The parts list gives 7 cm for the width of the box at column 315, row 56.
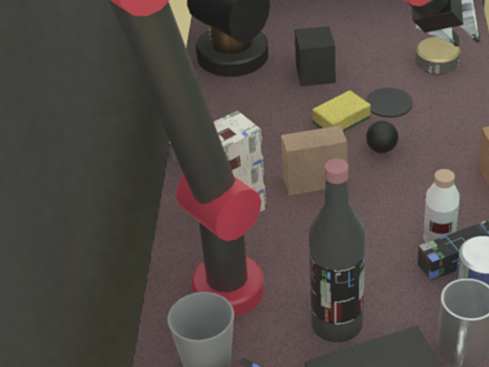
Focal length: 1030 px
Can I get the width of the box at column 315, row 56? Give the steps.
Physical span ≈ 7.0 cm (given)
Answer: 7.0 cm
